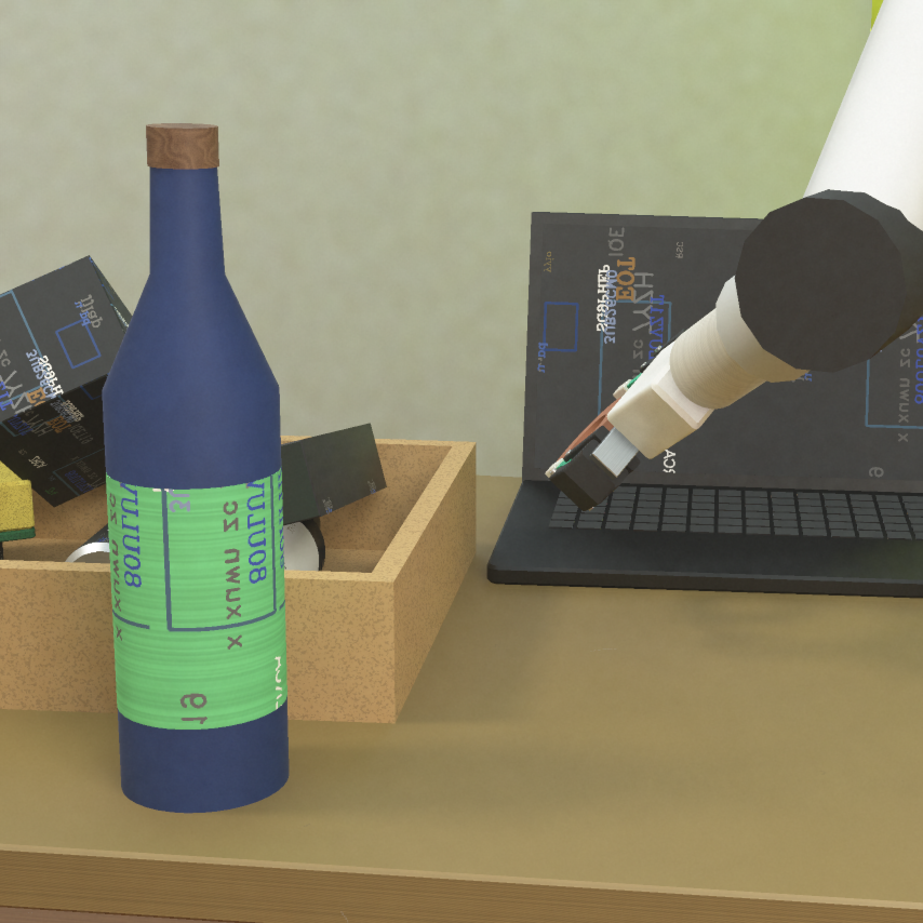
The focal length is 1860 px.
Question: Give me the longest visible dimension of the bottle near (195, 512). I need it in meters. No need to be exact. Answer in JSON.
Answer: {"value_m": 0.3}

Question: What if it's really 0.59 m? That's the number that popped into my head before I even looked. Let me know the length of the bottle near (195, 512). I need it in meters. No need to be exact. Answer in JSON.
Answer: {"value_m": 0.3}

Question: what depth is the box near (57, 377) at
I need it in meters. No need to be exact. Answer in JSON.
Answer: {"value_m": 1.03}

